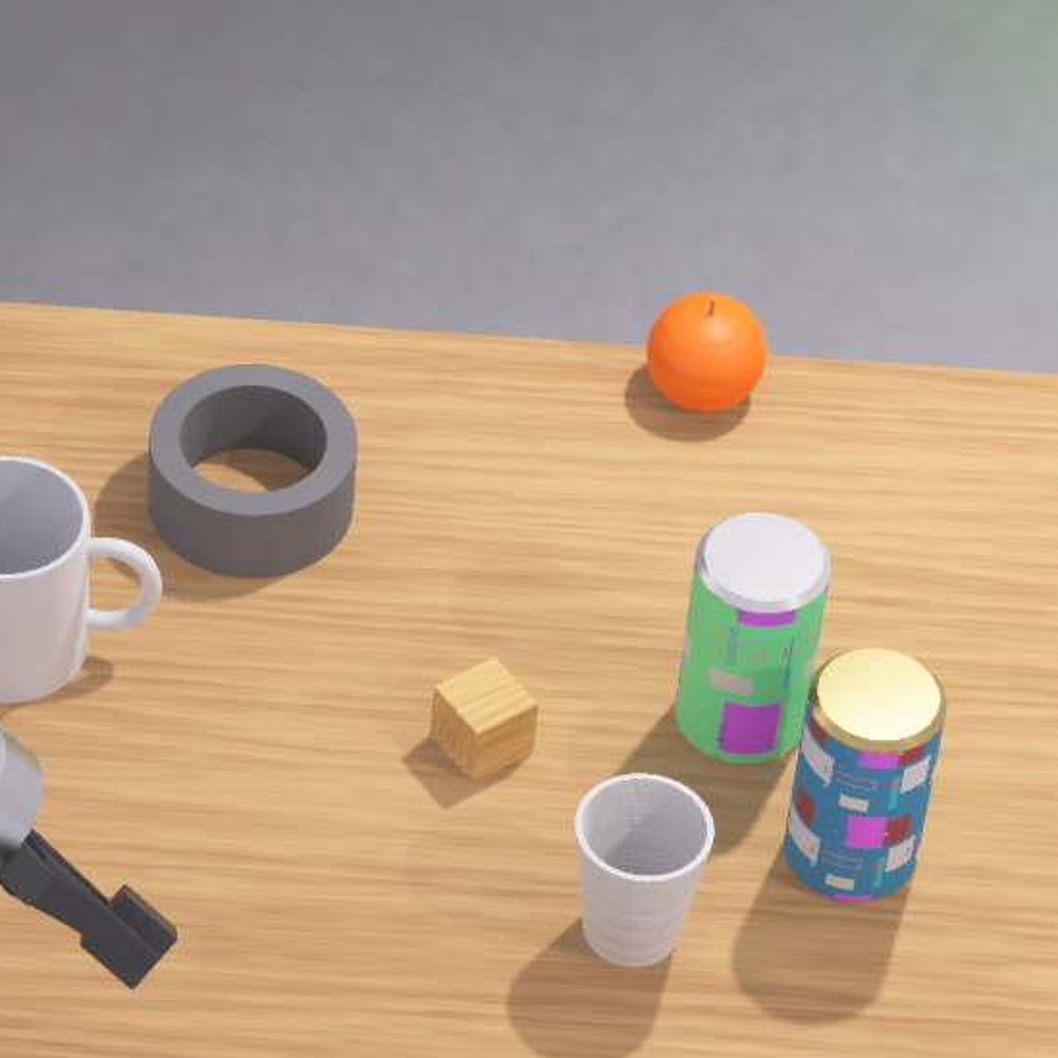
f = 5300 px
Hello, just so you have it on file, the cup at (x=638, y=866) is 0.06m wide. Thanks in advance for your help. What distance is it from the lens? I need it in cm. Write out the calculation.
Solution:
Real size ≈ 6.0 cm, as given
Edges: (576, 847), (694, 890)
Apparent size = √((694 − 576)² + (890 − 847)²) = 126 px
Distance from the camera = focal length × real size / apparent size = 5300 × 6.0 / 126 = 252.4 cm
